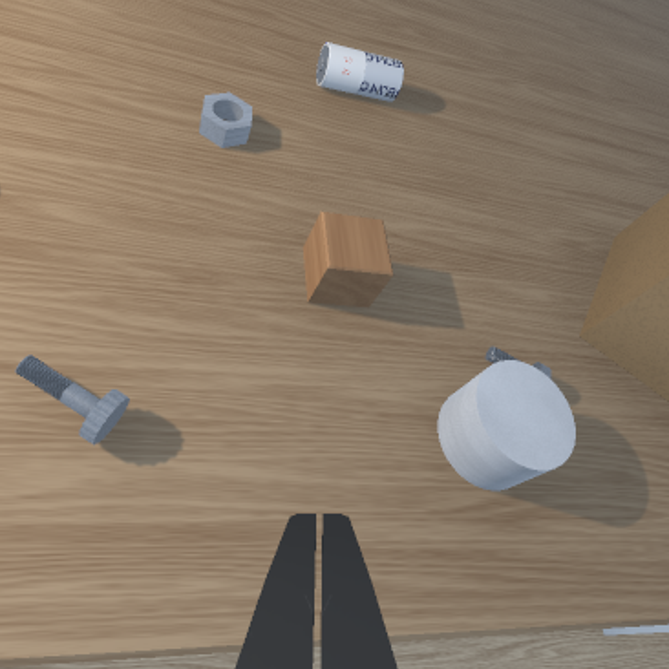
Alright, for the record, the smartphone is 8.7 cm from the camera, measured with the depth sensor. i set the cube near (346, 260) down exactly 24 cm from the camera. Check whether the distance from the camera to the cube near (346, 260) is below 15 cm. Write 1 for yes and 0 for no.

0

